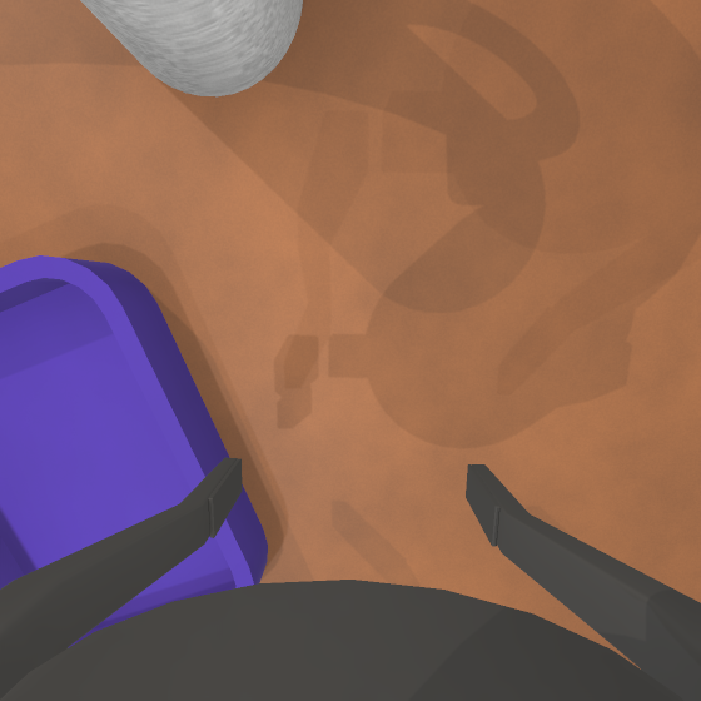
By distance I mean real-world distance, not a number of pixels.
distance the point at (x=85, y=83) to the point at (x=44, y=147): 30 millimeters
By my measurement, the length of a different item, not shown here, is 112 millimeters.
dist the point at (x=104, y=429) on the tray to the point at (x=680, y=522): 262 millimeters
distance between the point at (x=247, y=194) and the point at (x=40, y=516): 175 millimeters
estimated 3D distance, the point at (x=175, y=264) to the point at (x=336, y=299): 67 millimeters
